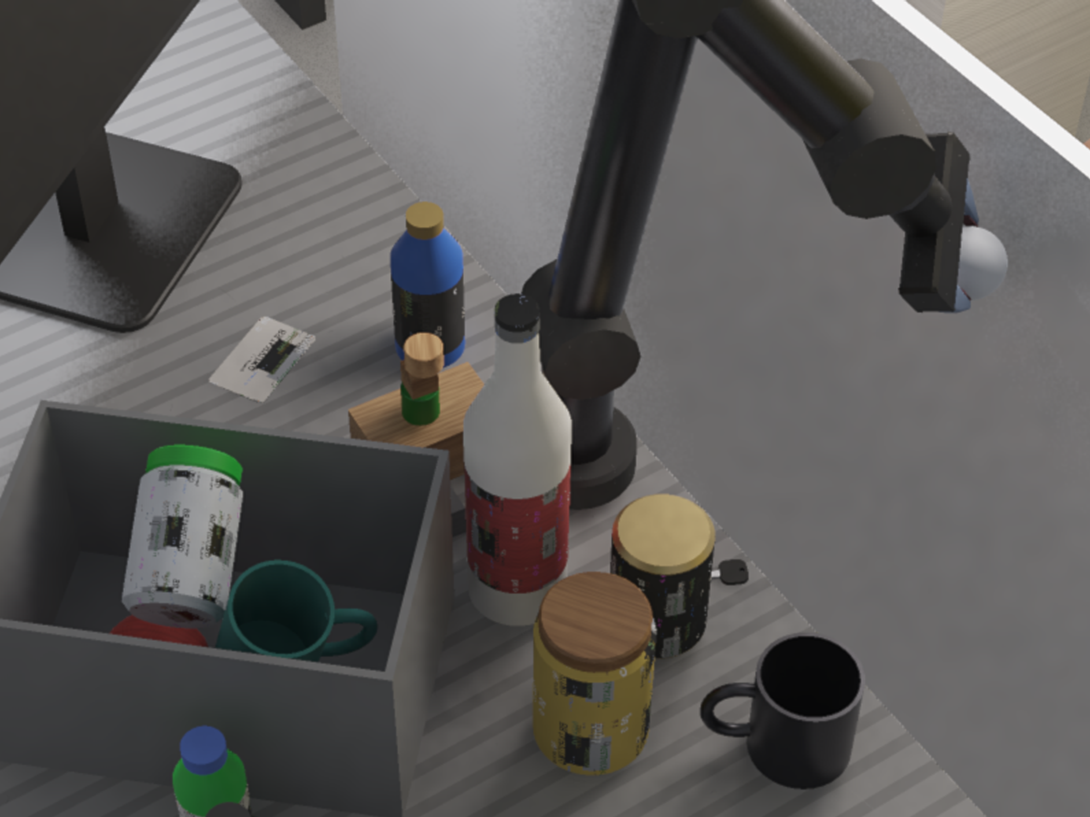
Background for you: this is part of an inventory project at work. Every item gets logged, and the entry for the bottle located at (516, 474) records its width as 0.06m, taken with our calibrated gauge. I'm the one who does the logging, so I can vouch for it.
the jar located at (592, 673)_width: 0.07m.
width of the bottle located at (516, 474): 0.06m.
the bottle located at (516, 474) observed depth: 1.27m.
